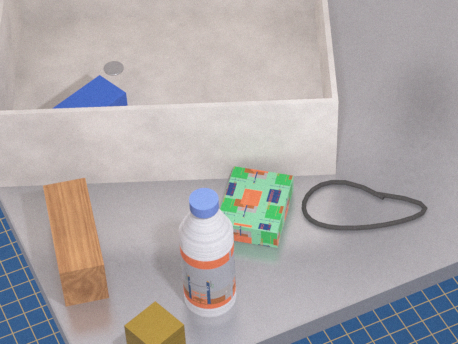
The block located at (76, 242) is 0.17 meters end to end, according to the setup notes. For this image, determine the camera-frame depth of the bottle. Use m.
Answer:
1.7 meters
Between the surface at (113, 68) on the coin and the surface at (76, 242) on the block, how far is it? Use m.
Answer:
0.4 meters
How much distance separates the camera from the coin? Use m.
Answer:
2.11 meters
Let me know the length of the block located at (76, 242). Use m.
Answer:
0.17 meters
